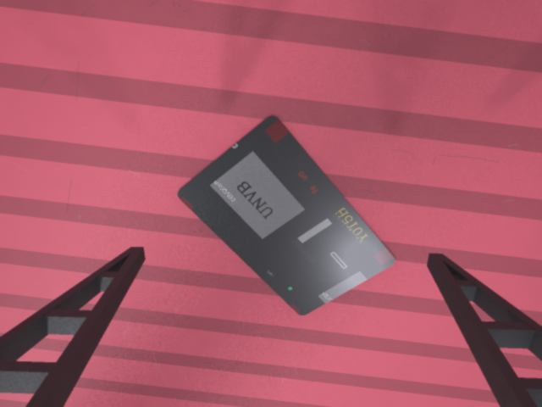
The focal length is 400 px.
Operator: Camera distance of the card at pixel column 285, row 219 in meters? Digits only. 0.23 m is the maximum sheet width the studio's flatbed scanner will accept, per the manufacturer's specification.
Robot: 0.171
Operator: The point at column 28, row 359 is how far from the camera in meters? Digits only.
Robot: 0.222
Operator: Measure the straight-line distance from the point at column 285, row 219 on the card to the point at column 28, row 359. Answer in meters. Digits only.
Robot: 0.169
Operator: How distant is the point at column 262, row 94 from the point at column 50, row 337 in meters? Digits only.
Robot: 0.171
